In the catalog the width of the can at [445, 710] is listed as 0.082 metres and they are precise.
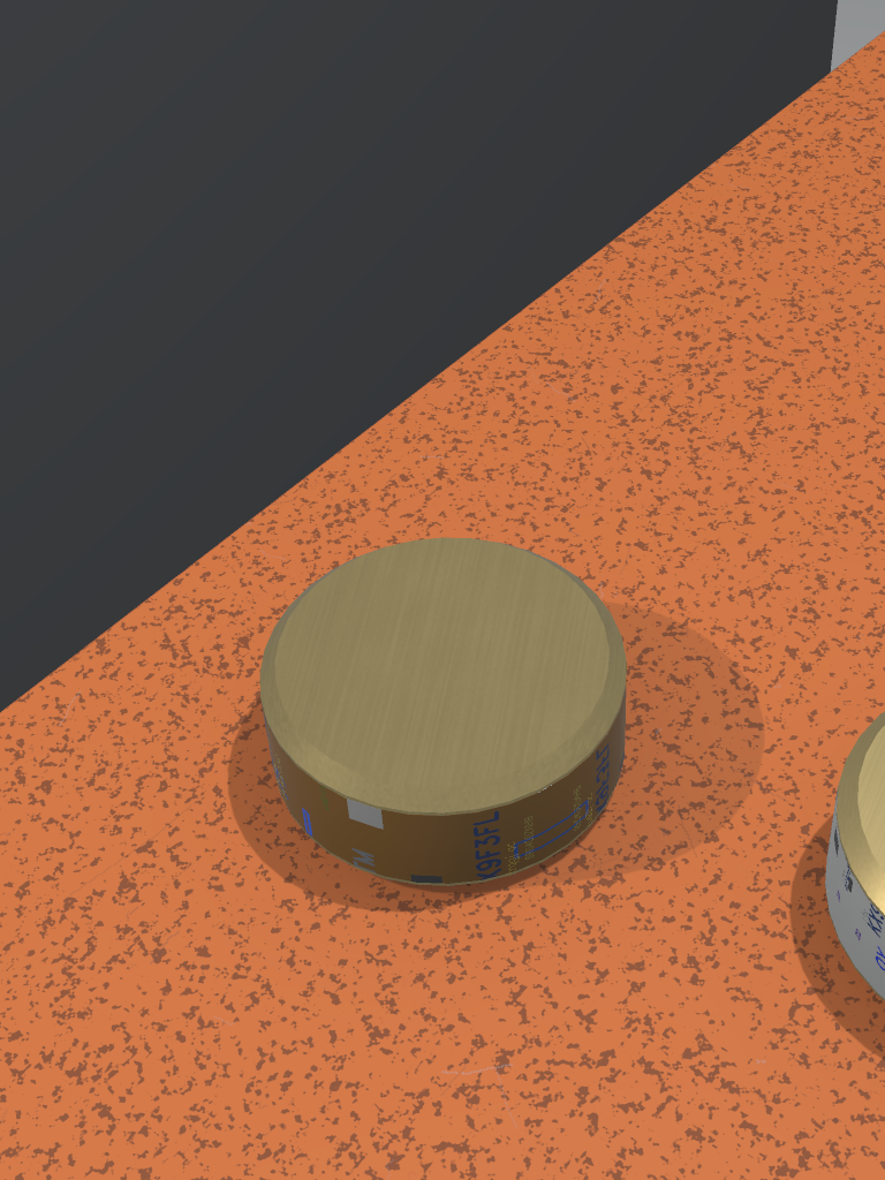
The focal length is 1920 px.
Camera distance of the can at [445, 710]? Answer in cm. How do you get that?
Physical size = 8.2 cm (your figure)
Opposite edges: (263, 712), (625, 712)
Size in the image = 625 − 263 = 362 px
Depth = focal length × physical size ÷ size in the image = 1920 × 8.2 ÷ 362 = 43.5 cm
